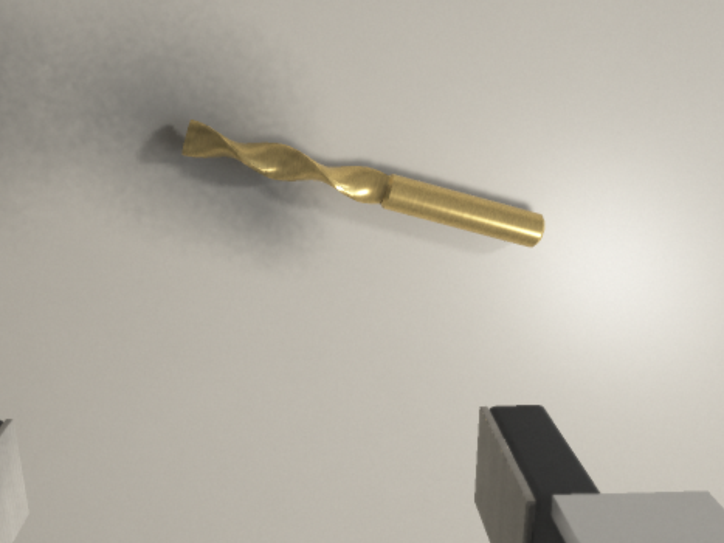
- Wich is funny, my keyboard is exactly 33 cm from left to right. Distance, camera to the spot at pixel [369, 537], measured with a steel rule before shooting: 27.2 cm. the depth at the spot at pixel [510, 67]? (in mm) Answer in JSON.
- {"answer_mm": 222}
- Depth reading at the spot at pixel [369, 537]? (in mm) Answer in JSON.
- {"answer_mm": 272}
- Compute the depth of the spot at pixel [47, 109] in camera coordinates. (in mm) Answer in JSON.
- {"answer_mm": 213}
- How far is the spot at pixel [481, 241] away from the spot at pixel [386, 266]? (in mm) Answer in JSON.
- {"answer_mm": 31}
